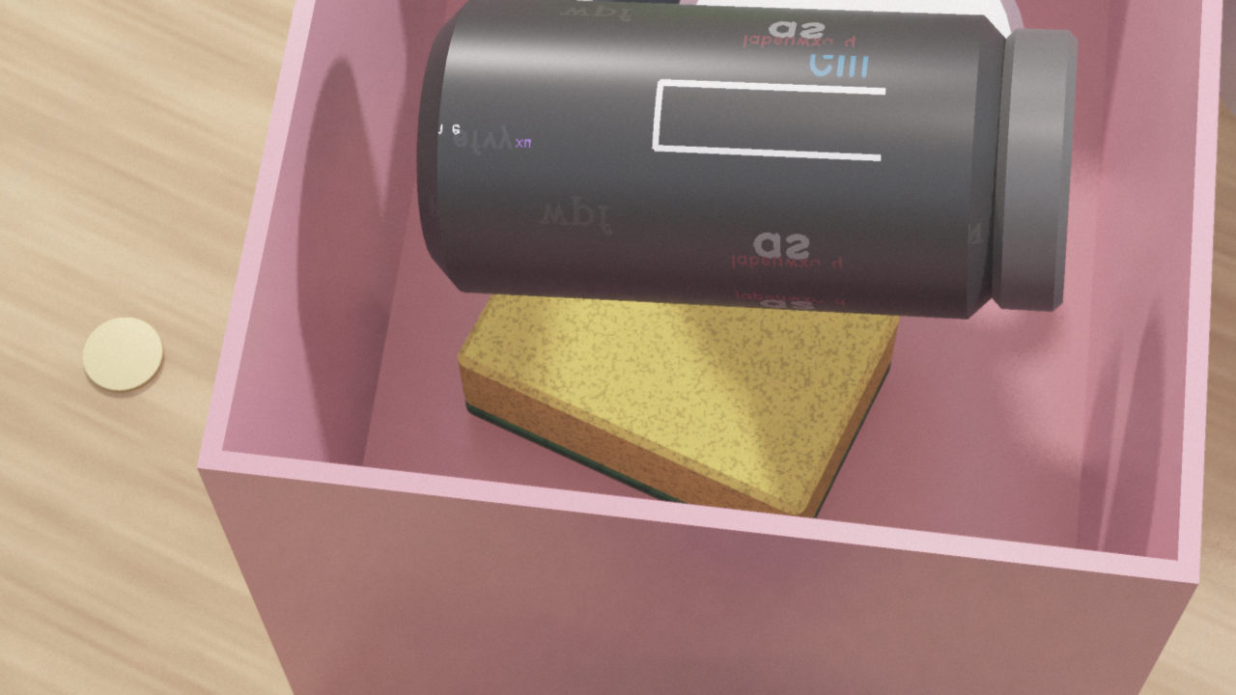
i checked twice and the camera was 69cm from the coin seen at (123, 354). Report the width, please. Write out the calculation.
Distance ≈ 69.0 cm (as stated)
Edges: (86, 373), (159, 337)
Size in the image = sqrt((159 - 86)^2 + (373 - 337)^2) = 81 px
Focal length ≈ 2640 px
Actual size = distance * size in the image / focal length = 69.0 * 81 / 2640 = 2.1 cm
